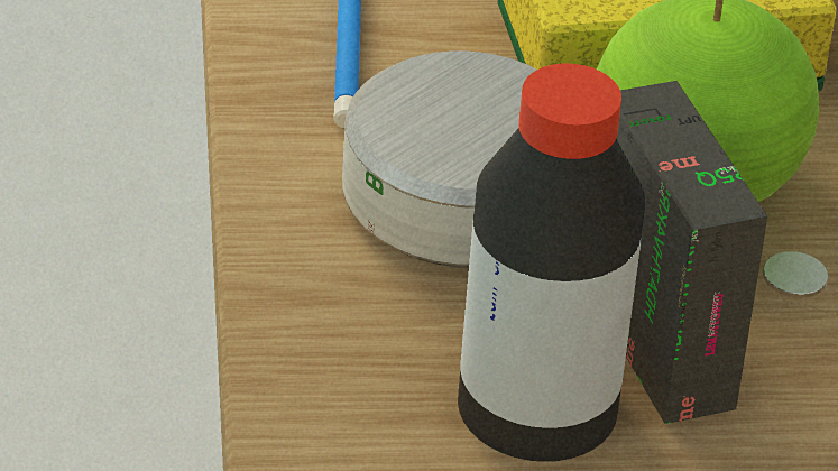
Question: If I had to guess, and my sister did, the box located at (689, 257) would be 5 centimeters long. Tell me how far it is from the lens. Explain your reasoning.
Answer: Actual size ≈ 10.3 cm
Endpoints: (687, 98), (702, 415)
Apparent size = √((702 − 687)² + (415 − 98)²) = 317 px
Focal length ≈ 3070 px
Depth = focal length × actual size / apparent size = 3070 × 10.3 / 317 = 99.8 cm
